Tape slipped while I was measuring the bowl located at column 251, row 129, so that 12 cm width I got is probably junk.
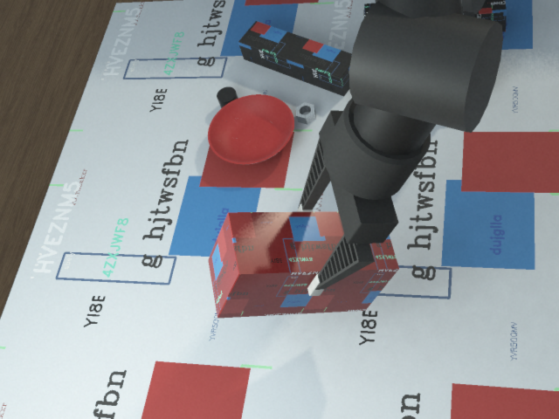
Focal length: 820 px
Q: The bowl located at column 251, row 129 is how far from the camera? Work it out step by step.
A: Real size ~ 12.1 cm
Endpoints: (211, 149), (290, 109)
Apparent size = sqrt((290 - 211)**2 + (149 - 109)**2) = 89 px
Distance = focal length * real size / apparent size = 820 * 12.1 / 89 = 111.5 cm
